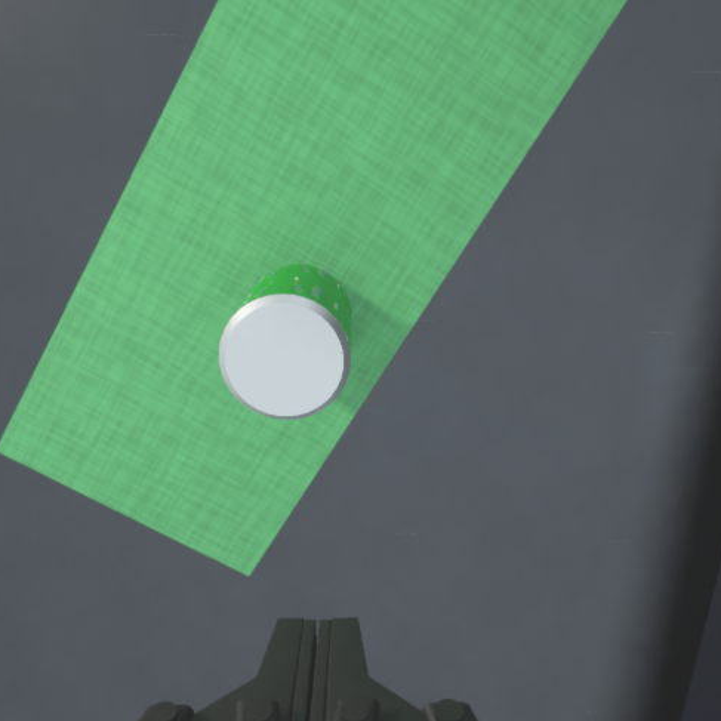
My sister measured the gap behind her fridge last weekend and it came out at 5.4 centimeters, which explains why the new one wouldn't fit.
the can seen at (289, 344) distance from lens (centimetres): 36.9
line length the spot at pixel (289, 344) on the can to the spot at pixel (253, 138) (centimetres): 15.8
